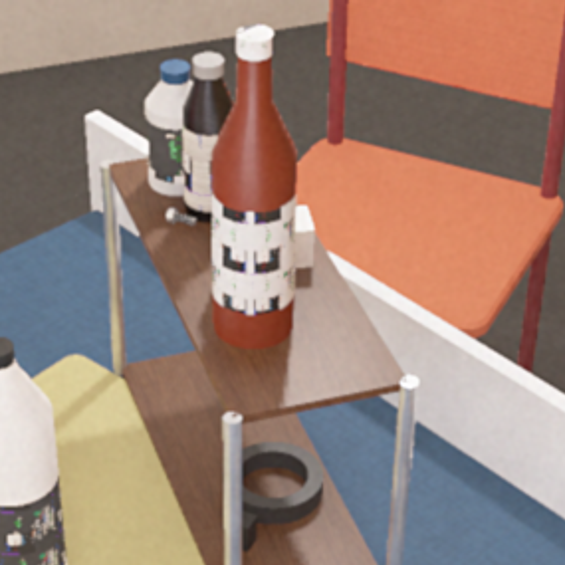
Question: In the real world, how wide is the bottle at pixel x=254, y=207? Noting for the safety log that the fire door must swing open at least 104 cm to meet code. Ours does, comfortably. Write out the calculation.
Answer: Depth: about 148.0 cm
Edge pixels: (213, 187), (296, 187)
Apparent size = 296 - 213 = 83 px
Focal length: about 1690 px
Actual size = depth * apparent size / focal length = 148.0 * 83 / 1690 = 7.3 cm
